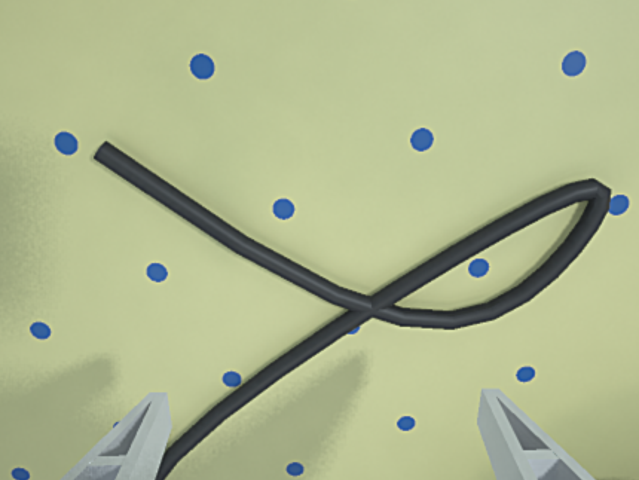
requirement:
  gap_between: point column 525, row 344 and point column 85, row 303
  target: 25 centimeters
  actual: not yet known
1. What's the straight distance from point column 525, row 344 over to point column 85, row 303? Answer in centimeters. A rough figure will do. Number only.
12
